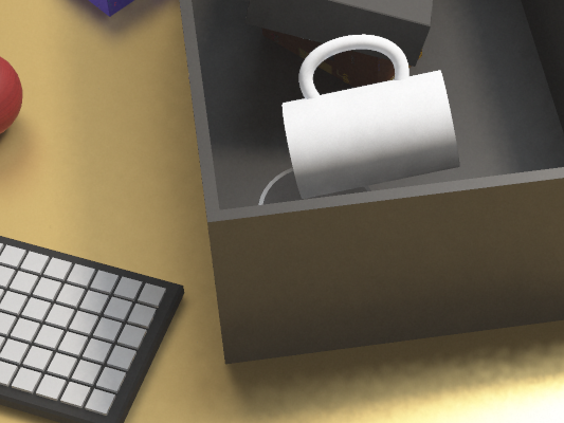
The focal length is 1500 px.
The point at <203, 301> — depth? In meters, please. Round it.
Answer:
I'd say 1.12 meters.
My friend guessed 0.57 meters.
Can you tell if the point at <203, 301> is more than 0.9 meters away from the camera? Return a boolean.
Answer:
True
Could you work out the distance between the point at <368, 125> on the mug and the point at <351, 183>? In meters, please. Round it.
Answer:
Just about 0.05 meters.
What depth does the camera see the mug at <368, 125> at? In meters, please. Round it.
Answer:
Roughly 1.02 meters.
